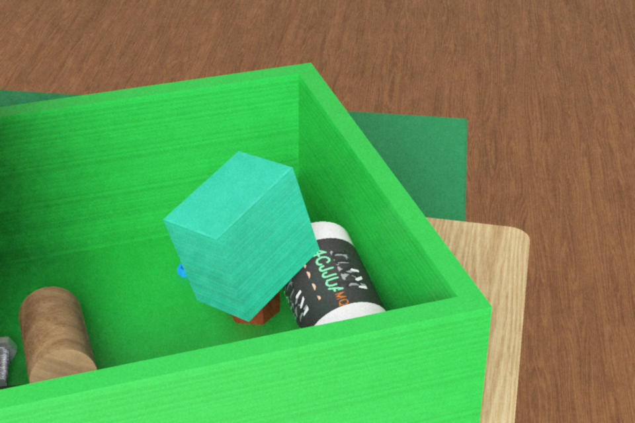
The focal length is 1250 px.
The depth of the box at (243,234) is 69.4 centimetres.
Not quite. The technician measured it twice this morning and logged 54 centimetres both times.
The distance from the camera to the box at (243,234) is 54 centimetres.
